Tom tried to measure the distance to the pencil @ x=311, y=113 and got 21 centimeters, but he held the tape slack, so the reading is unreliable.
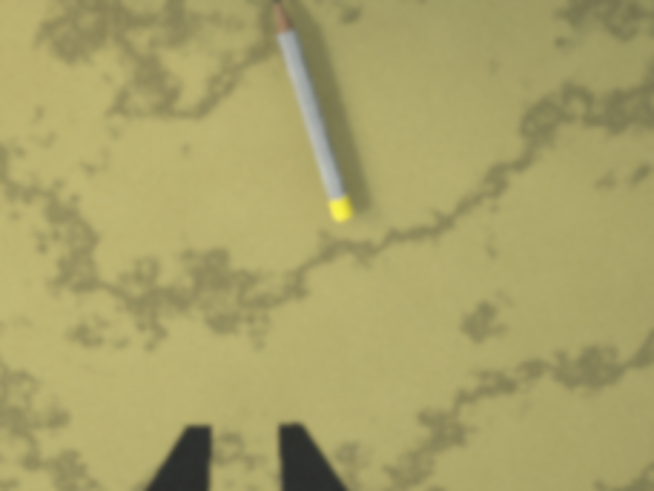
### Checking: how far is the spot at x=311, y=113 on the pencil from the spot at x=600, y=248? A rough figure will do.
14 centimeters.

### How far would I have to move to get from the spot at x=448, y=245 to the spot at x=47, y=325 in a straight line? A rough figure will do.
17 centimeters.

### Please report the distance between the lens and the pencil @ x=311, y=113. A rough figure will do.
25 centimeters.

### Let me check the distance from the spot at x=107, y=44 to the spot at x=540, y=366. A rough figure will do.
23 centimeters.

